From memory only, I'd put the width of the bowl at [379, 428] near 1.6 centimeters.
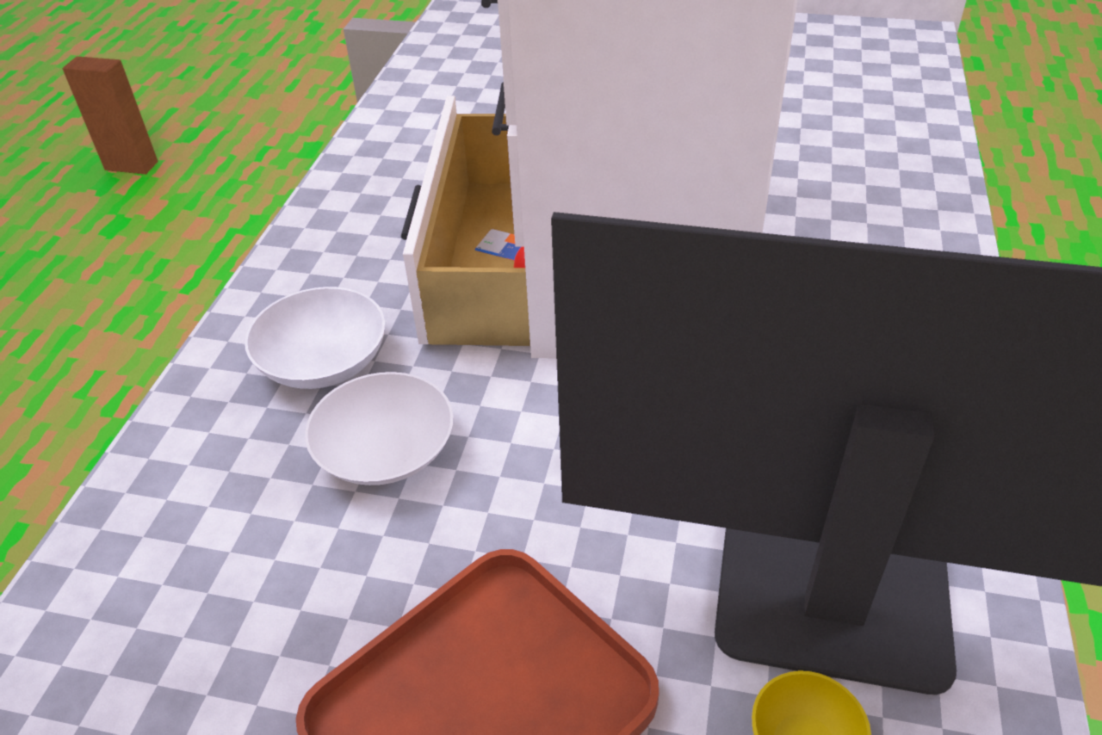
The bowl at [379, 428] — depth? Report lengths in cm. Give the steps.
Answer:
Physical size: about 16.6 cm
Endpoints: (307, 449), (451, 408)
Size in the image = sqrt((451 - 307)^2 + (449 - 408)^2) = 150 px
Focal length: about 950 px
Depth = focal length * physical size / size in the image = 950 * 16.6 / 150 = 105.1 cm
